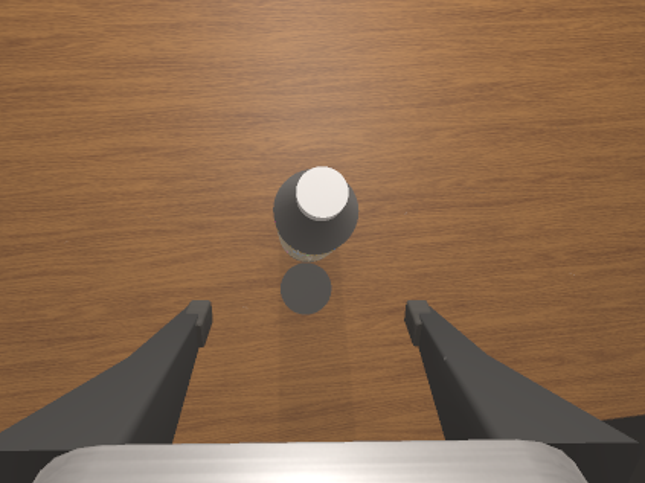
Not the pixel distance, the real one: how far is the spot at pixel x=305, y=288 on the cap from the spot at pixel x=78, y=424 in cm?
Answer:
31 cm
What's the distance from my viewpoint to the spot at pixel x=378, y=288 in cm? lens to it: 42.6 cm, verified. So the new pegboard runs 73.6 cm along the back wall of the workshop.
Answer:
42.6 cm
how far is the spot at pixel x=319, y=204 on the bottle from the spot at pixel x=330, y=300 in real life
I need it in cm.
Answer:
20.8 cm
